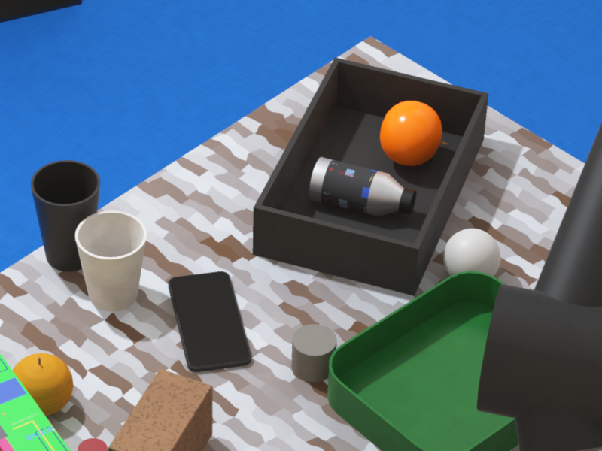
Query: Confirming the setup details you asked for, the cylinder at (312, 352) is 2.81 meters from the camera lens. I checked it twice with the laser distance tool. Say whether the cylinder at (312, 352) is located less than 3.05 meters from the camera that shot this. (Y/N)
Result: Y
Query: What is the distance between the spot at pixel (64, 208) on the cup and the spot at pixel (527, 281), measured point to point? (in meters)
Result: 0.61
